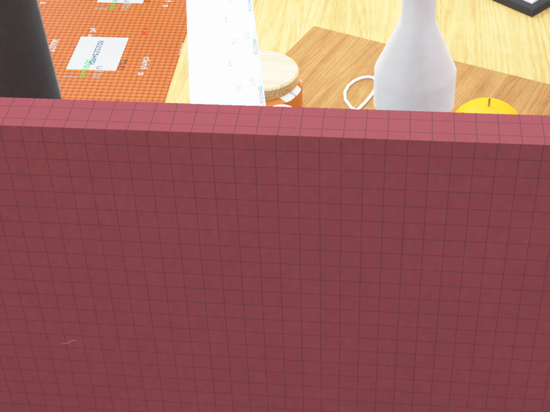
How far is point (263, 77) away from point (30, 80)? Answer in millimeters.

455 mm

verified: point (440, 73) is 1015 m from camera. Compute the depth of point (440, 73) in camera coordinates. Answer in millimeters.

1015 m can't be right. It looks like about 1015 mm.

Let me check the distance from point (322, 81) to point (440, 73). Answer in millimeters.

370 mm

